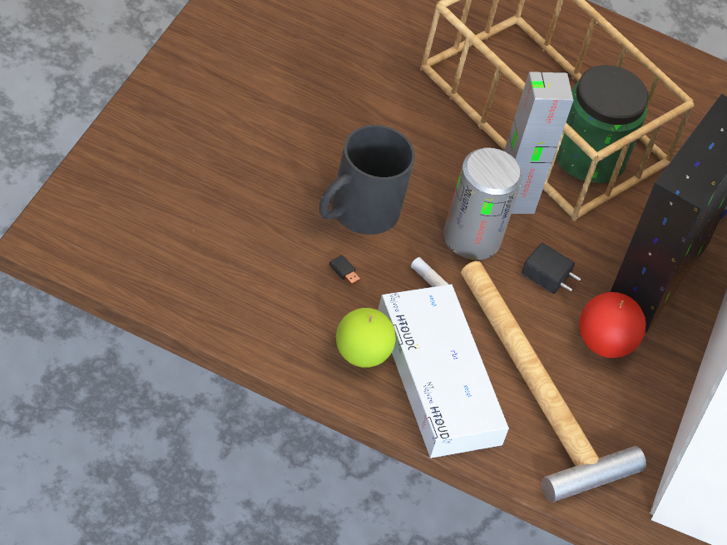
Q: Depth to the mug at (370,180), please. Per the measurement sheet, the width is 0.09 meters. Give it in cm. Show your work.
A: Actual span ≈ 9.0 cm, as given
Opposite edges: (339, 165), (405, 193)
Span in the image = √((405 − 339)² + (193 − 165)²) = 72 px
Focal length ≈ 2070 px
Depth = focal length × actual span / span in the image = 2070 × 9.0 / 72 = 258.8 cm
